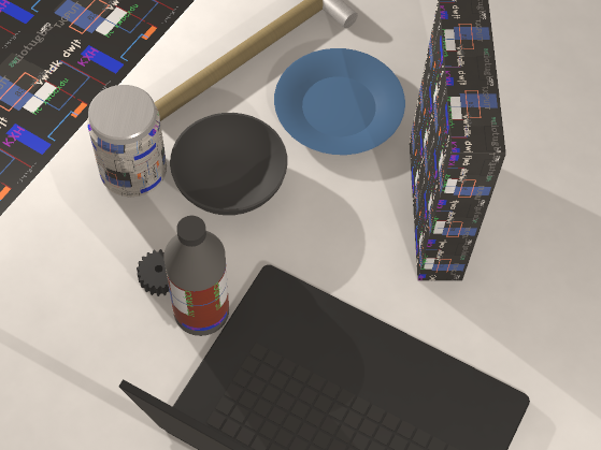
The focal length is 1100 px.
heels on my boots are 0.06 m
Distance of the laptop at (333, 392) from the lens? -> 1.25 m
